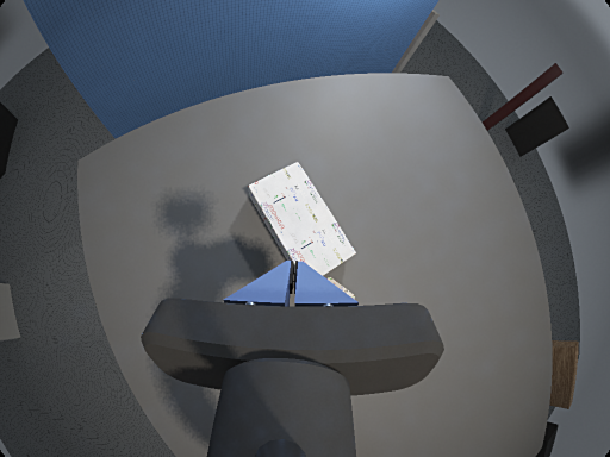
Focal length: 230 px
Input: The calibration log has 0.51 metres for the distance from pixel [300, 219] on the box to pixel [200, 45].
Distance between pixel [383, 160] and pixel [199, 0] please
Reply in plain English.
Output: 0.52 metres
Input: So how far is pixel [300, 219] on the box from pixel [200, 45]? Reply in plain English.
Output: It's 0.51 metres.
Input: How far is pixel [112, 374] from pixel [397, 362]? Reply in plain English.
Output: I get 1.69 metres.
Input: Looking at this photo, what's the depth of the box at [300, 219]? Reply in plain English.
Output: It's 0.31 metres away.
